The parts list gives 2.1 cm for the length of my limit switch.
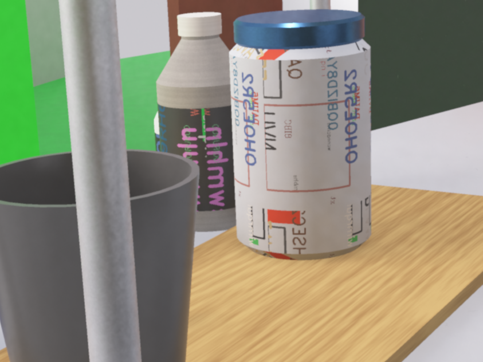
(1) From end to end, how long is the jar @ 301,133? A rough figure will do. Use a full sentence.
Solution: The longest visible dimension of the jar @ 301,133 is 15 cm.
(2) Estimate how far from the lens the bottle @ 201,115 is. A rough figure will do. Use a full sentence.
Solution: Seen from the camera, the bottle @ 201,115 lies at a depth of 73 cm.
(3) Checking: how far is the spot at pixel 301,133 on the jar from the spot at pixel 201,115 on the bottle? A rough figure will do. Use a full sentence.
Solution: A straight line from the spot at pixel 301,133 on the jar to the spot at pixel 201,115 on the bottle would be 12 cm long.
